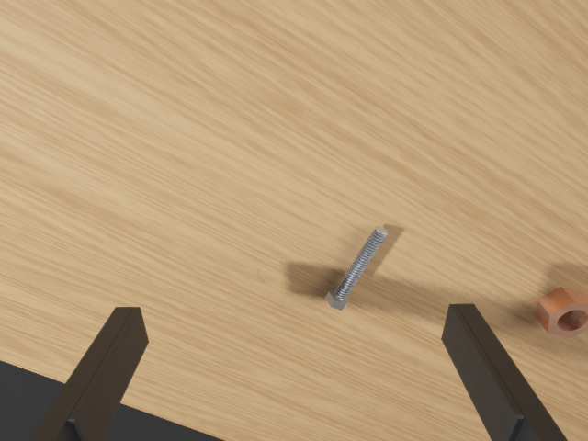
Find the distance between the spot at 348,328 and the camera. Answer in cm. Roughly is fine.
18
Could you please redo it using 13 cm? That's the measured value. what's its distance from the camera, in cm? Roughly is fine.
13
